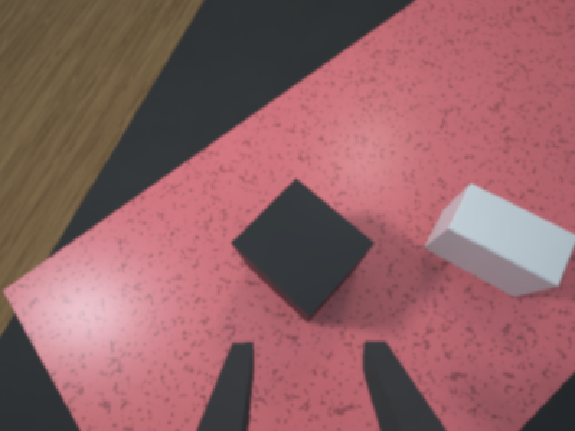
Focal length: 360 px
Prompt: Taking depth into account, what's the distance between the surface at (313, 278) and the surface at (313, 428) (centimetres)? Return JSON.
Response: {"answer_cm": 11}

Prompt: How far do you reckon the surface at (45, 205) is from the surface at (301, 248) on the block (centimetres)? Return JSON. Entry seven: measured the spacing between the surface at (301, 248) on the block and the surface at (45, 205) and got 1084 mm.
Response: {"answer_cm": 108.4}

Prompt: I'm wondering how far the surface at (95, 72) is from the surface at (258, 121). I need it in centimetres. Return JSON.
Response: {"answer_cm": 112.2}

